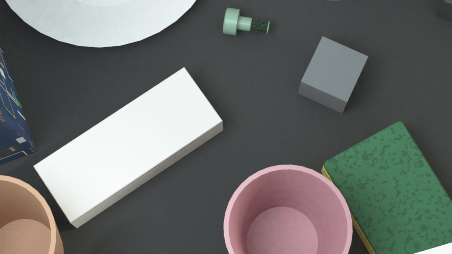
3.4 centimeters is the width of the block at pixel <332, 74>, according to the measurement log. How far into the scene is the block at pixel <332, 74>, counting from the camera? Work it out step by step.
Physical span ~ 3.4 cm (as stated)
Opposite edges: (309, 64), (355, 84)
Span in pixels = sqrt((355 - 309)**2 + (84 - 64)**2) = 50 px
Focal length ~ 910 px
Distance = focal length * physical span / span in pixels = 910 * 3.4 / 50 = 61.9 cm
